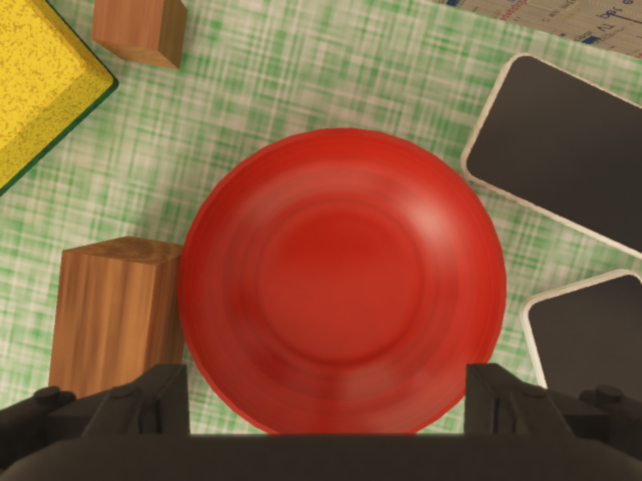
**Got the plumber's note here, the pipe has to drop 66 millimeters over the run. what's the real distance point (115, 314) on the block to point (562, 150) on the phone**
around 244 millimeters

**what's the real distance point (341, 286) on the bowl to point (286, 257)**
around 36 millimeters

